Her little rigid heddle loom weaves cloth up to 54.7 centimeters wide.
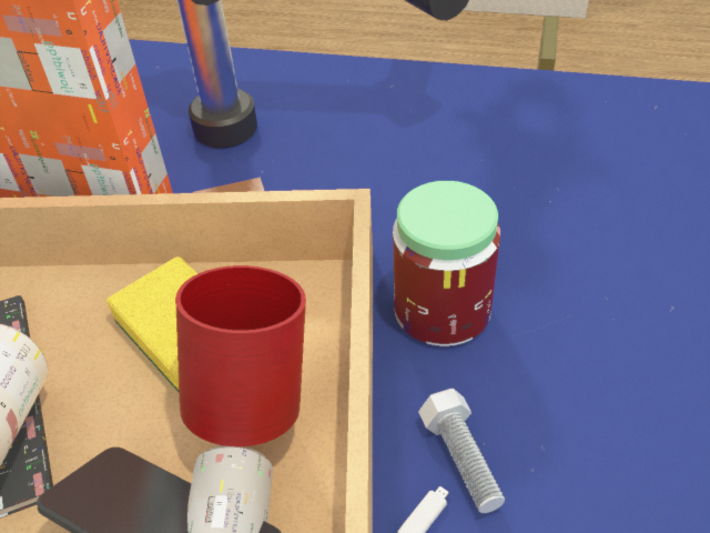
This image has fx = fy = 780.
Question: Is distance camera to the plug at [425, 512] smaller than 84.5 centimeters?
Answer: yes

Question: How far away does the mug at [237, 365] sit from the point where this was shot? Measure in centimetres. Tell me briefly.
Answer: 48.5 centimeters from the camera.

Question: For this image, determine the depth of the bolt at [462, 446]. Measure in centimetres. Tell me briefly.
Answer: Around 54.4 centimeters.

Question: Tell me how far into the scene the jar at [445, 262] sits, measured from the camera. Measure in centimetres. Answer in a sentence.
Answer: The jar at [445, 262] sits about 56.3 centimeters away.

